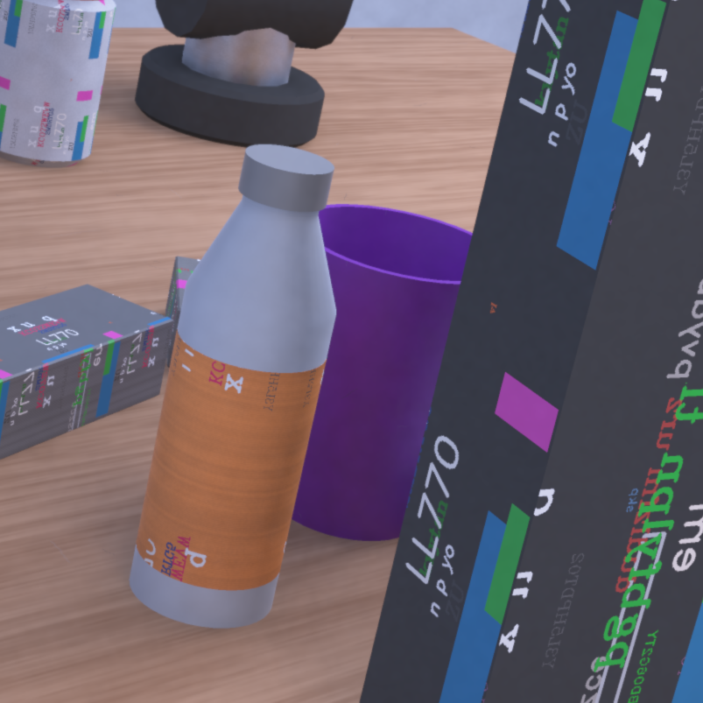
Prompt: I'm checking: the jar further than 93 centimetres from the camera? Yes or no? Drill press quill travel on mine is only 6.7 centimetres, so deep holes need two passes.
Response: Yes

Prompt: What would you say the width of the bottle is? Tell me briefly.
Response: Measured across, the bottle comes to 5.1 centimetres.

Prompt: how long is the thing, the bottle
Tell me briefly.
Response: The span of the bottle along its longest direction is 16.8 centimetres.

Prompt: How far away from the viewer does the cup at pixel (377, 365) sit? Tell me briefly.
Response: The camera sees the cup at pixel (377, 365) at a depth of 75.8 centimetres.

